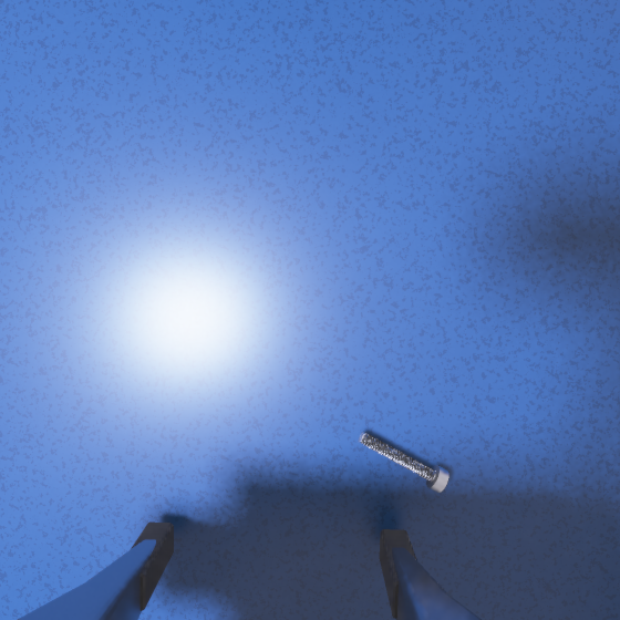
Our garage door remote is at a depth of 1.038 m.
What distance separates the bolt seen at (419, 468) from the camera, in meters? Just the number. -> 0.135
